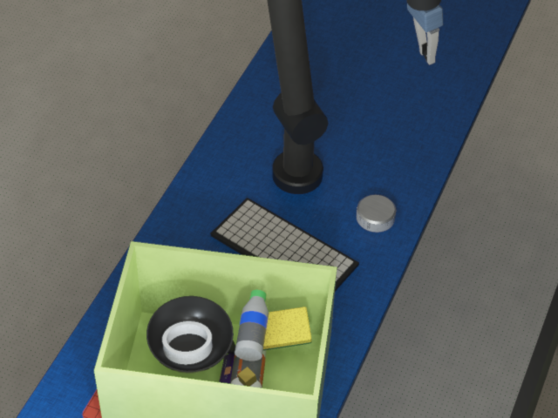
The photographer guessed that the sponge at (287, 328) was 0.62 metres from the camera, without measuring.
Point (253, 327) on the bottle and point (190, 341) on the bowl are 0.14 metres apart.
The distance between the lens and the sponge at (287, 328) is 2.37 metres.
